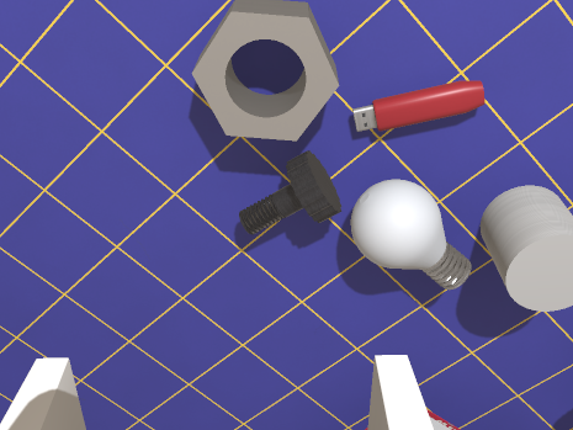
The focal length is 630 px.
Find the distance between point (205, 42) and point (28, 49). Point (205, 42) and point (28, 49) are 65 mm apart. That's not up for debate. 65 mm
